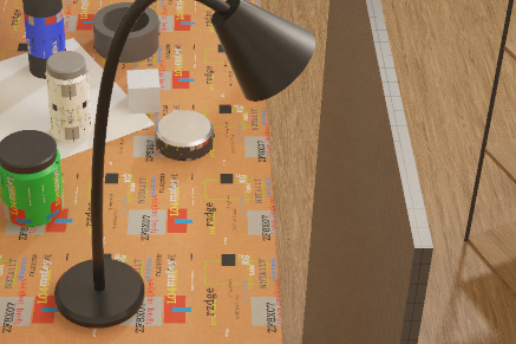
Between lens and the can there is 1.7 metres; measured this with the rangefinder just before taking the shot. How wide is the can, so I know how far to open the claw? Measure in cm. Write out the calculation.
Distance = 170.0 cm (your figure)
Opposite edges: (156, 135), (213, 135)
Apparent size = 213 - 156 = 57 px
Focal length ≈ 1210 px
Actual size = distance × apparent size / focal length = 170.0 × 57 / 1210 = 8.0 cm
